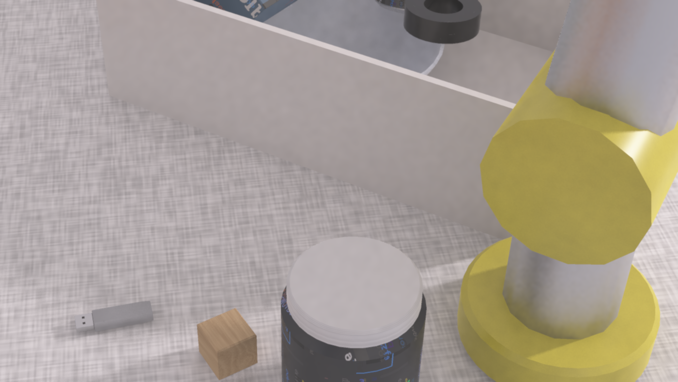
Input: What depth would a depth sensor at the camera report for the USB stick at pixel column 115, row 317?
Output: 30.6 inches
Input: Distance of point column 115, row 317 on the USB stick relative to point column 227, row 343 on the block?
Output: 3.6 inches
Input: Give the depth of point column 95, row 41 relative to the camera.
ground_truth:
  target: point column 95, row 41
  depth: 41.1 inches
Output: 41.1 inches
